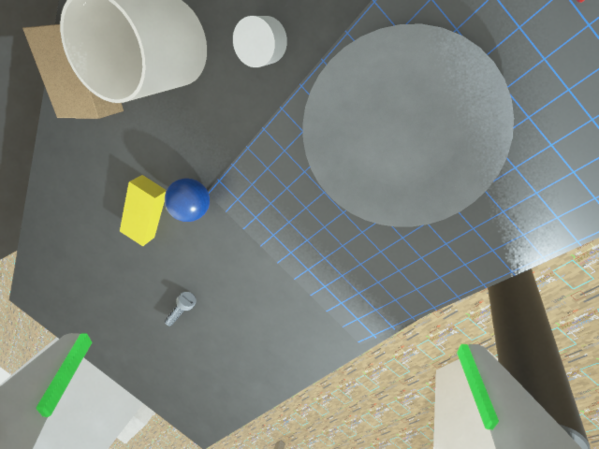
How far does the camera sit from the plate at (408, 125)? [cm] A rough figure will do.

36 centimeters

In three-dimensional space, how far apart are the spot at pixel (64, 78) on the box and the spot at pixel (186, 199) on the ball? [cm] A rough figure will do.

20 centimeters

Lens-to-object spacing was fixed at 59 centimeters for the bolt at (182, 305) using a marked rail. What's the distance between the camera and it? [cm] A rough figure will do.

59 centimeters

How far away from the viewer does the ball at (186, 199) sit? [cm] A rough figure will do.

45 centimeters

